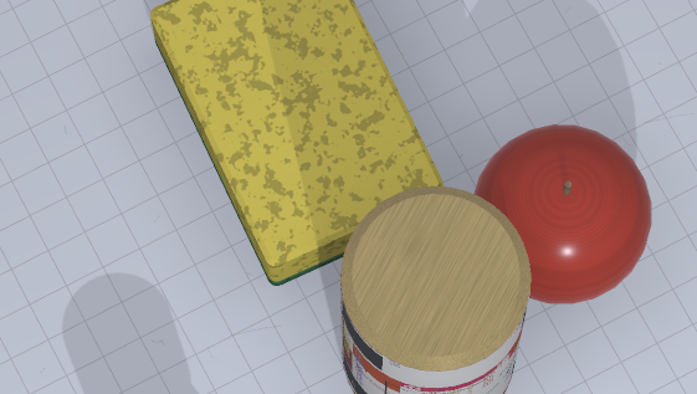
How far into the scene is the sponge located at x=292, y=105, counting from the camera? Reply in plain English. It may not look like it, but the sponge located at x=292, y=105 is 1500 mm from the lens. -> The camera sees the sponge located at x=292, y=105 at a depth of 1500 mm.
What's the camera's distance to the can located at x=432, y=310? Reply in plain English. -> Measured from the camera, the can located at x=432, y=310 is 1361 mm away.
